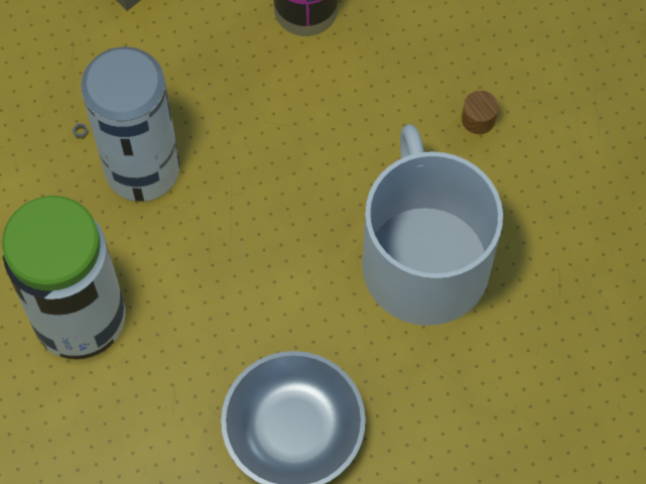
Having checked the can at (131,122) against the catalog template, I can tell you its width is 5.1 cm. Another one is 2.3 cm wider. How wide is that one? That would be 7.4 cm.
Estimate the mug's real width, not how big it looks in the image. 9.1 cm wide.
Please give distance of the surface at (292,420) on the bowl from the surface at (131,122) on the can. Straight line: 22.2 cm.
